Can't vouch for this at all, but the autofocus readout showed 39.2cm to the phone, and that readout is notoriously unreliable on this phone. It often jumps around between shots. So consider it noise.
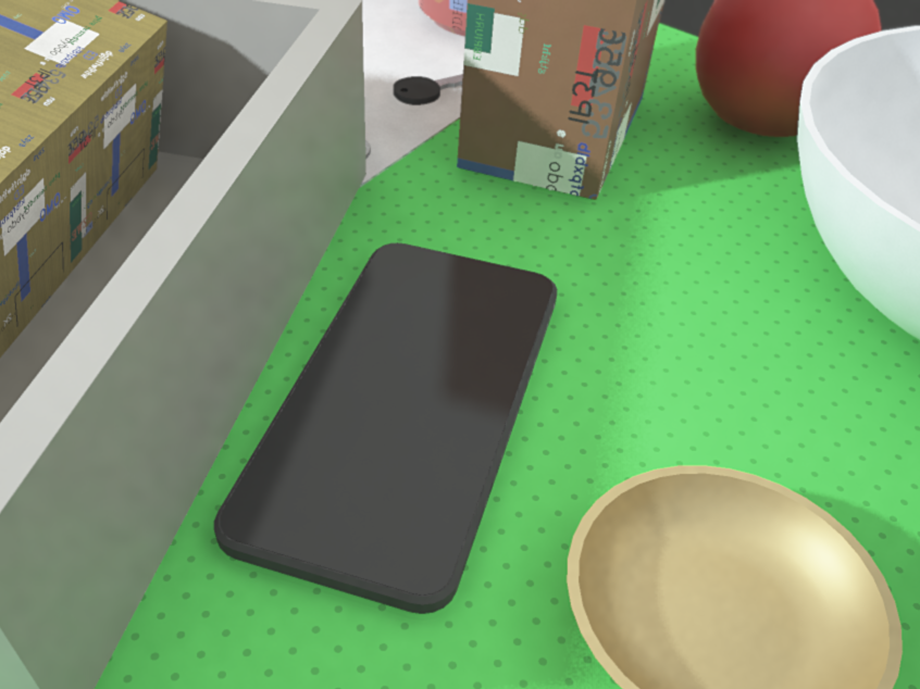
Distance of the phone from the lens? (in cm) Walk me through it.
Actual span ≈ 7.3 cm
Endpoints: (294, 384), (503, 456)
Span in the image = √((503 - 294)² + (456 - 384)²) = 221 px
Focal length ≈ 890 px
Distance = focal length · actual span / span in the image = 890 · 7.3 / 221 = 29.4 cm
